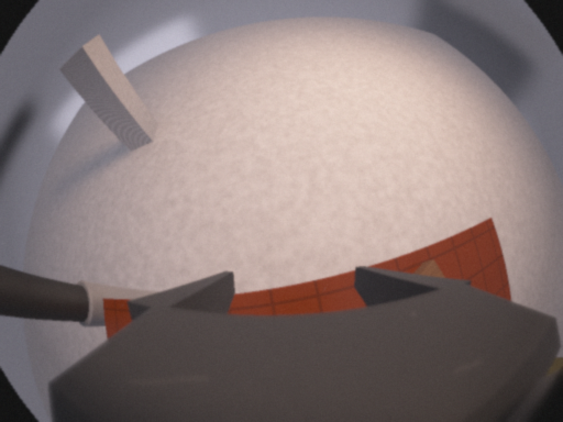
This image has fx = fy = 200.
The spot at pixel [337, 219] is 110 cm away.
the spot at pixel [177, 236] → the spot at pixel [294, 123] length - 115 cm
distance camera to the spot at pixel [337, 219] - 110 cm
